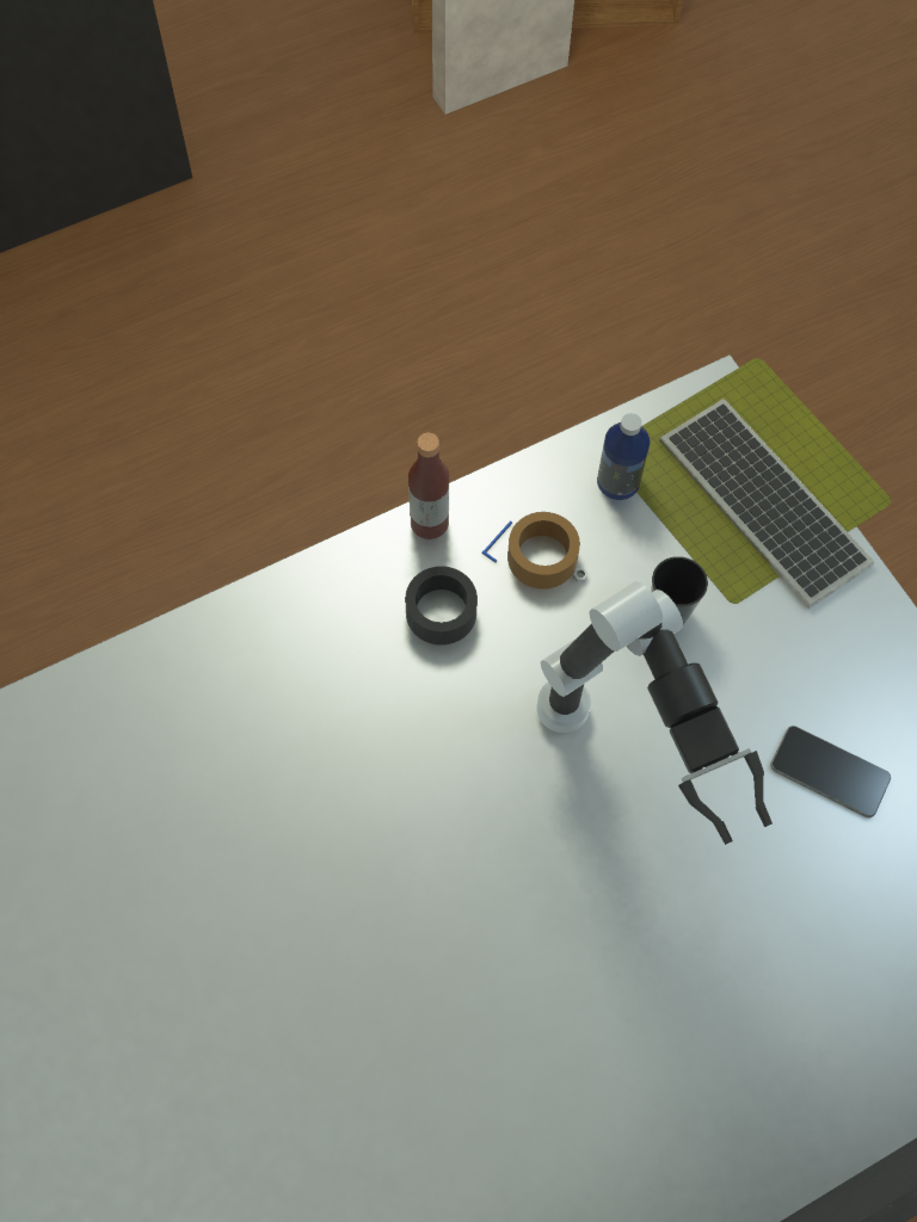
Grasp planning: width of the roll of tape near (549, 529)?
0.1 m.
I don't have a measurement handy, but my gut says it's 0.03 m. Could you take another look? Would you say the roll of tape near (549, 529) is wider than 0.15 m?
No.
